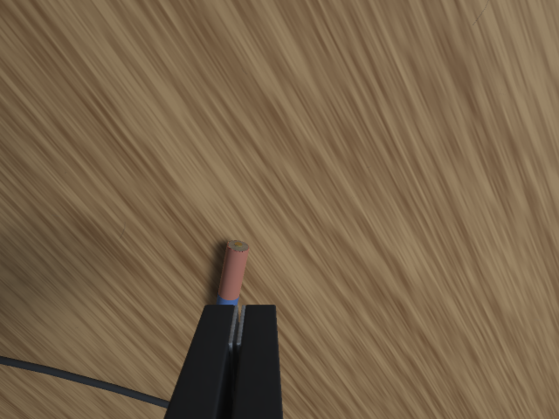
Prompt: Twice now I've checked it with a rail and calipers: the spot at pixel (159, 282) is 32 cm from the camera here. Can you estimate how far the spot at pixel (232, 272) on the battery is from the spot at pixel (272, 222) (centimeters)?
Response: Straight line: 5 cm.

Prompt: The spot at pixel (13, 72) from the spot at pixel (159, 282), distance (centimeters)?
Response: I get 20 cm.

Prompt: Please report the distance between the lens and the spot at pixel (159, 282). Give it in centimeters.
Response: The depth is 32 cm.

